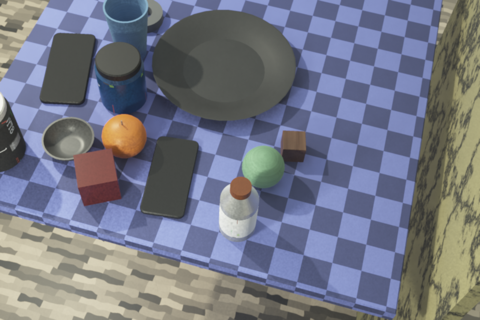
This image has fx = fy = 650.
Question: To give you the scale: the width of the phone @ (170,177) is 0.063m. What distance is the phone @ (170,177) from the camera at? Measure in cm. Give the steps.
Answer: True size = 6.3 cm (your figure)
Edges: (148, 172), (191, 182)
Size in the image = √((191 - 148)² + (182 - 172)²) = 44 px
Depth = focal length · true size / size in the image = 650 · 6.3 / 44 = 93.1 cm
